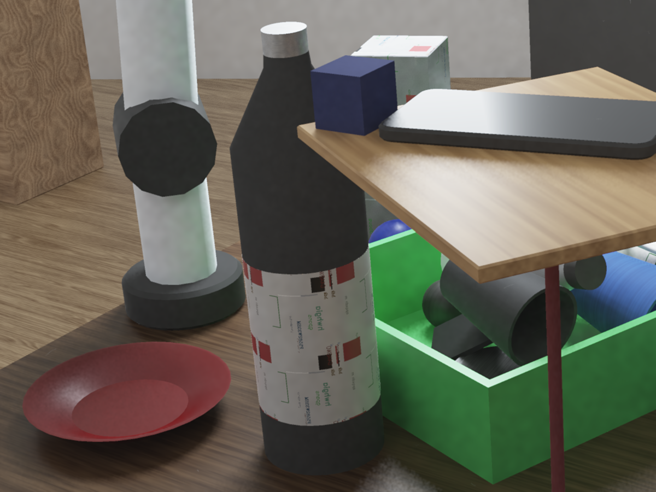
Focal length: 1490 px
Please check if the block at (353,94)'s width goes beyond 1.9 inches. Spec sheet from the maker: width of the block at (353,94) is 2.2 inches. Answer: yes
